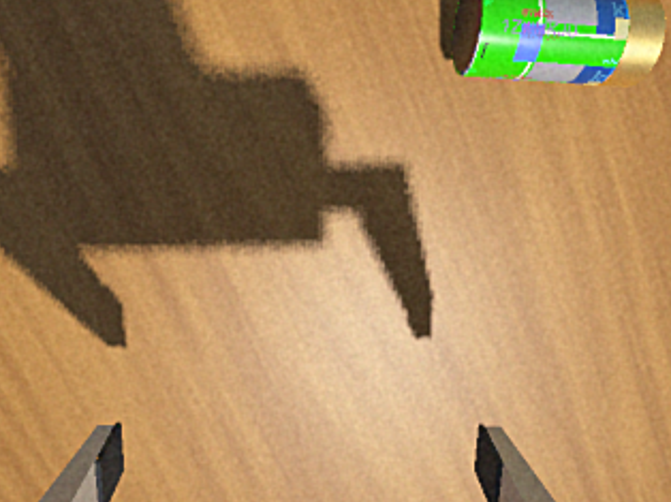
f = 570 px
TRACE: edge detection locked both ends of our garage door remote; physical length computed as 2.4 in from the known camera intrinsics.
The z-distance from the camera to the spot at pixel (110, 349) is 7.4 in.
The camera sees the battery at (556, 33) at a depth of 5.7 in.
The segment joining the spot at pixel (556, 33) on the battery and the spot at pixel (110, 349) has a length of 6.5 in.
